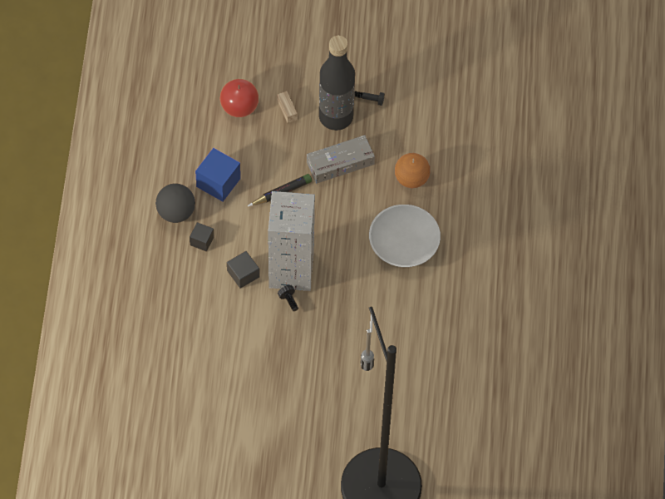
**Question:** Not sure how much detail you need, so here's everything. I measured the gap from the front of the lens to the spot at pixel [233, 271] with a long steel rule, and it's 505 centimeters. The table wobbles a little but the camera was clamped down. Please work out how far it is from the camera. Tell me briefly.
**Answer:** 505 centimeters, as you mentioned.

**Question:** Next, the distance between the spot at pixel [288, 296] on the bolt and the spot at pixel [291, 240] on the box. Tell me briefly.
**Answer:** Straight line: 18 centimeters.

